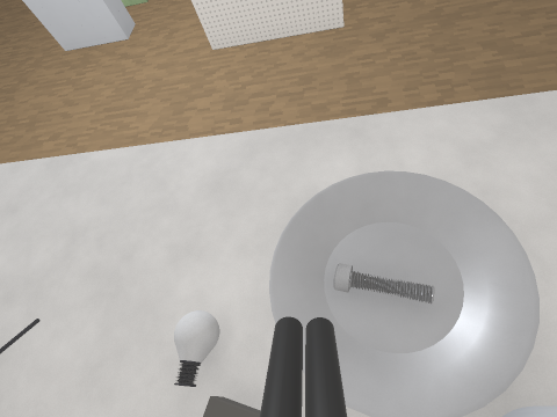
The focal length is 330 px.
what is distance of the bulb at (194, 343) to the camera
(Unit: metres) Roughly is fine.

Depth: 0.21 metres.

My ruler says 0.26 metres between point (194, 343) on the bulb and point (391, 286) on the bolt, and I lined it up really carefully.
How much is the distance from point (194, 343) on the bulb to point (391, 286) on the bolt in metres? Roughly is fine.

The stated value is 0.26 metres.

